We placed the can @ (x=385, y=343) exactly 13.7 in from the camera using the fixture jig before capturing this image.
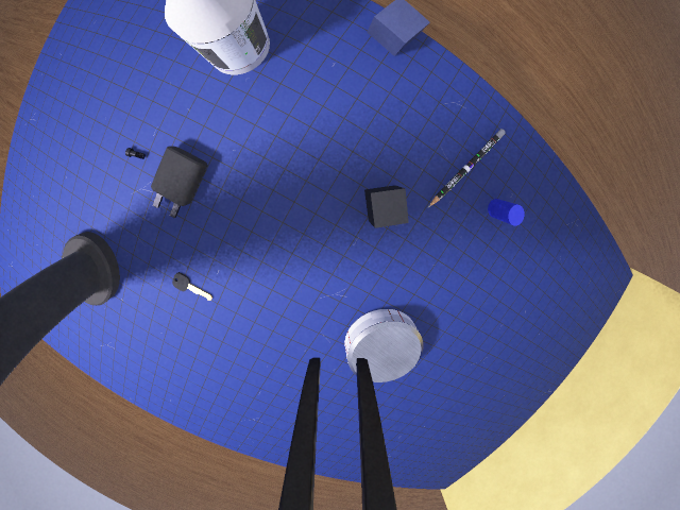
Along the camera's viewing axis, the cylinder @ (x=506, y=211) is 12.1 in out.
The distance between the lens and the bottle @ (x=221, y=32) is 6.5 in.
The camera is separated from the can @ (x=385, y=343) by 13.7 in.
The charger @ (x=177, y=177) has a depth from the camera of 10.8 in.
